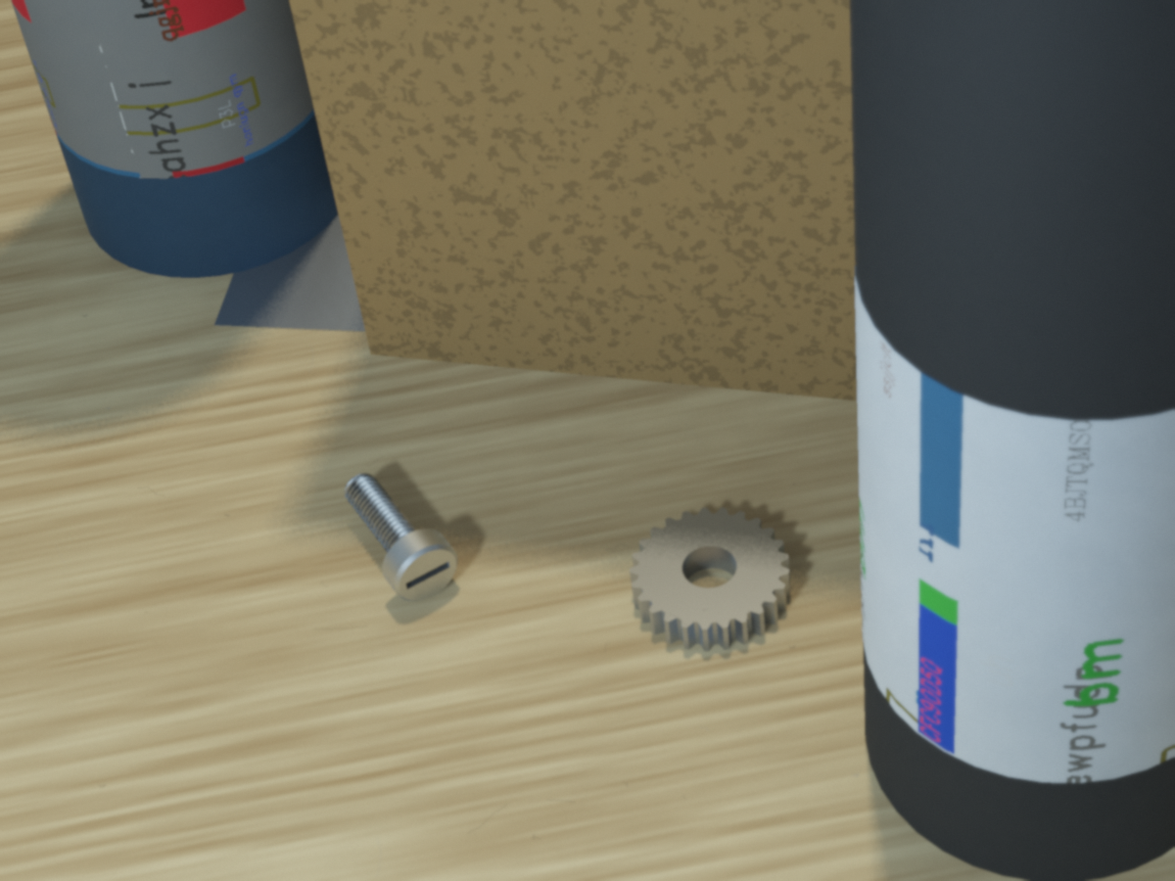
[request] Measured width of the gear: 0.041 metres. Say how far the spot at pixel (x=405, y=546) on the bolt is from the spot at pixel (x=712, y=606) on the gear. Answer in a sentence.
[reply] The vector from the spot at pixel (x=405, y=546) on the bolt to the spot at pixel (x=712, y=606) on the gear has a length of 0.082 metres.
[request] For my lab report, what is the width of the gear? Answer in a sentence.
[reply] The physical width of the gear comes out to 0.041 metres.
